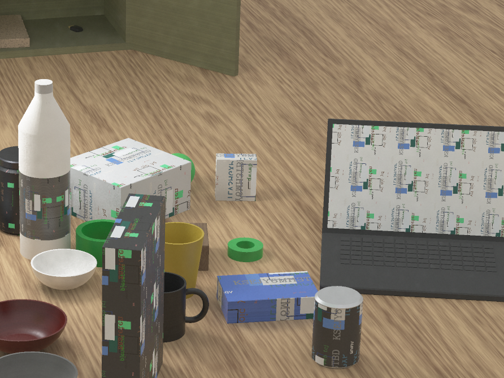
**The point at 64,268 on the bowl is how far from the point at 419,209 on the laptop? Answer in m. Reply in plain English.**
0.64 meters

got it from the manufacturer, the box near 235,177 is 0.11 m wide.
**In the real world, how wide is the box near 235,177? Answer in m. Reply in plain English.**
0.11 meters wide.

